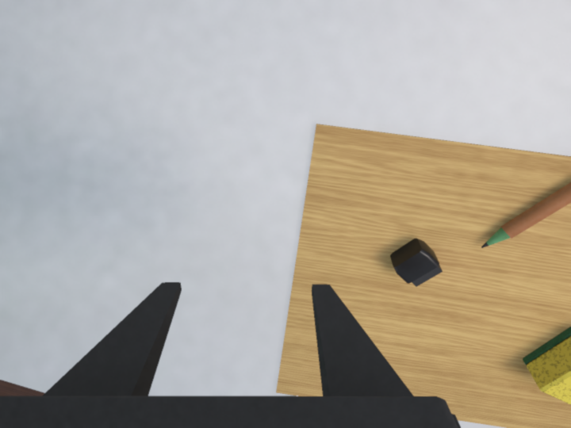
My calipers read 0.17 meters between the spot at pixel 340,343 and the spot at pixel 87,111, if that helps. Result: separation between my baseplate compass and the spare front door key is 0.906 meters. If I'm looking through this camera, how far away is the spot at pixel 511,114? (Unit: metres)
0.154 meters

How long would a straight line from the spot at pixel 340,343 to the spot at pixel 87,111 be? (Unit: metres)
0.17 meters

